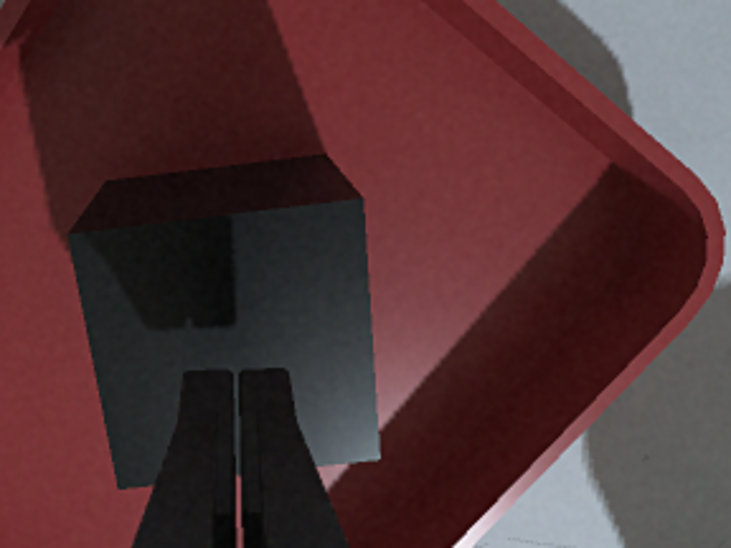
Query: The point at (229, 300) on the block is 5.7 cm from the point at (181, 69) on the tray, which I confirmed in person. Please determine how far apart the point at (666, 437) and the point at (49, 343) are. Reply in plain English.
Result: Straight line: 14.8 cm.
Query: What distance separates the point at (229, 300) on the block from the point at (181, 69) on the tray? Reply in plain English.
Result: It comes to 5.7 cm.
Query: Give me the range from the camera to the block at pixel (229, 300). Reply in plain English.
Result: It's 12.7 cm away.
